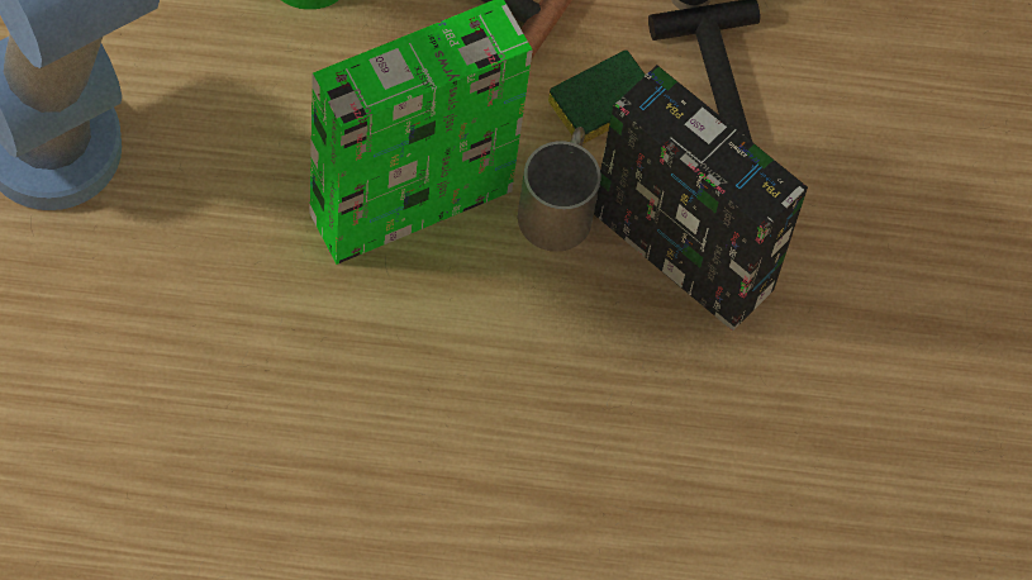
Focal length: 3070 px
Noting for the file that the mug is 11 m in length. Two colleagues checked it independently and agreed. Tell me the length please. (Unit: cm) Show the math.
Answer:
11 m can't be right, so I'll go by the picture.
Distance from the camera ≈ 298.8 cm
Edge pixels: (550, 249), (567, 141)
Apparent size = √((567 − 550)² + (249 − 141)²) = 109 px
Actual size = distance from the camera × apparent size ÷ focal length = 298.8 × 109 ÷ 3070 = 10.6 cm
